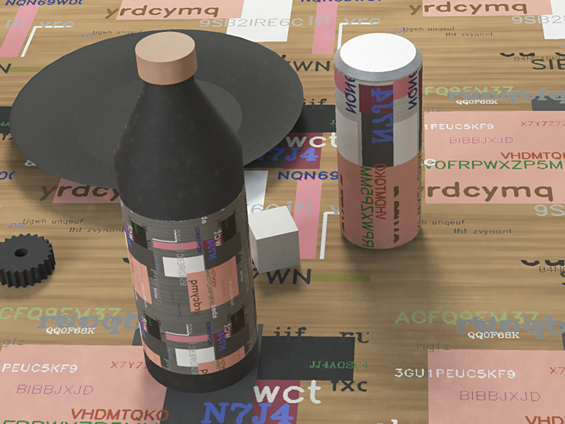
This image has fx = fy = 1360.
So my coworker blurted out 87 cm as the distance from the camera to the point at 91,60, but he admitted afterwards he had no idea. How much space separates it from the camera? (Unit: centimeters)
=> Roughly 105.6 cm.
